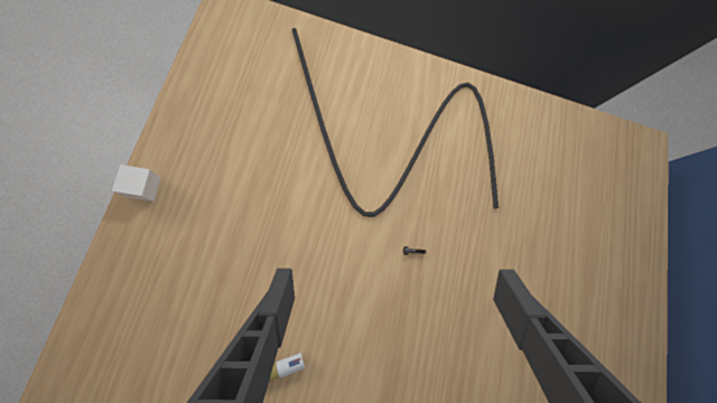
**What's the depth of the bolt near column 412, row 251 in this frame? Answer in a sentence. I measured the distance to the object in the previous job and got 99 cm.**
It's roughly 35 cm from the lens.

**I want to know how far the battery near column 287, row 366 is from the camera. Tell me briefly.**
Around 30 cm.

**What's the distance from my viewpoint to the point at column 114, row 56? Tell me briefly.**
114 cm or so.

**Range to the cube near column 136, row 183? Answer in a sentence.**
That's 30 cm.

